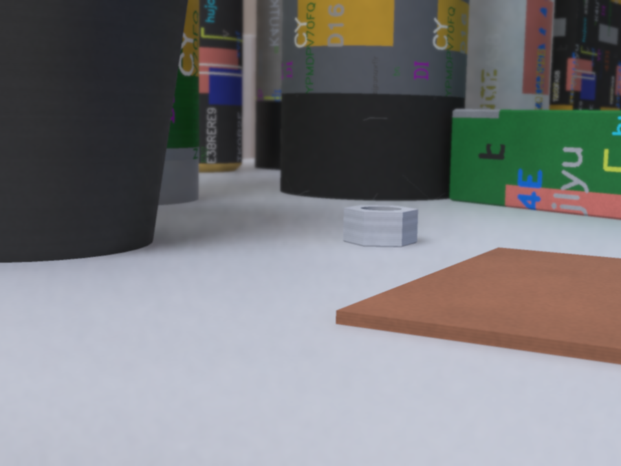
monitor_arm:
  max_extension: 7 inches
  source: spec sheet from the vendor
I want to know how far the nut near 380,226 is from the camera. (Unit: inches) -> Roughly 8.3 inches.
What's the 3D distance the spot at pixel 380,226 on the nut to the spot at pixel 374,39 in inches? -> ~5.2 inches
